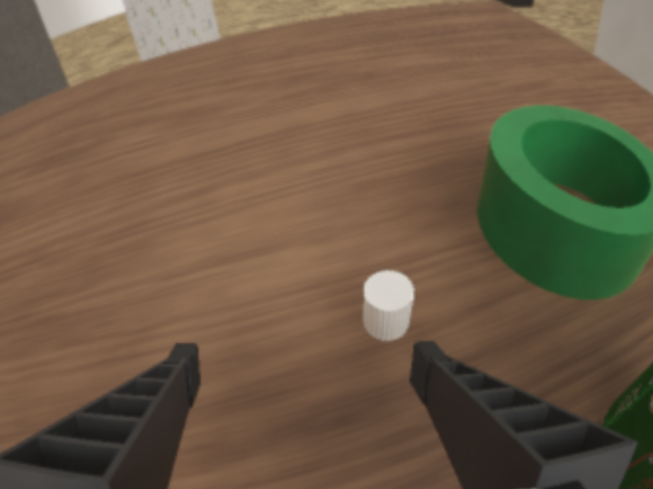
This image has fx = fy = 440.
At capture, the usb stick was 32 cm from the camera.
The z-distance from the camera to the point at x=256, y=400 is 17.5 cm.
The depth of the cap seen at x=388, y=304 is 17.6 cm.
